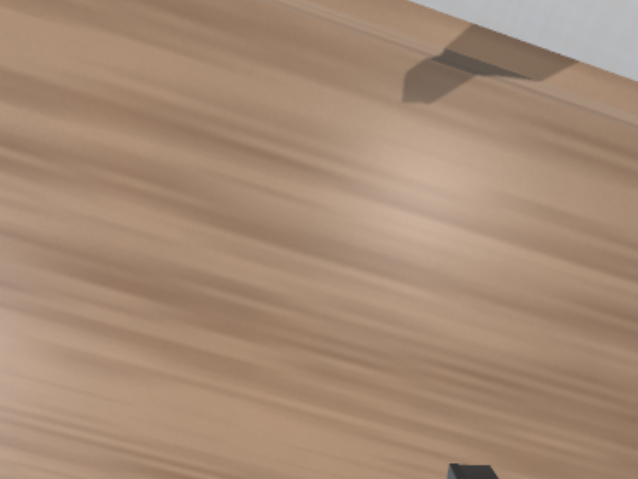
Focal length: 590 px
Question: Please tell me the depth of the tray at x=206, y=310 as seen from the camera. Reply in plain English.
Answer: It's 14.2 centimetres away.

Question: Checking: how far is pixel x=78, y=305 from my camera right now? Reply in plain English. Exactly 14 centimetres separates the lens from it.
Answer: It's 14 centimetres away.

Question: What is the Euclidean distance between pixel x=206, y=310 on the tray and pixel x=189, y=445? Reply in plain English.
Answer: 4.1 centimetres

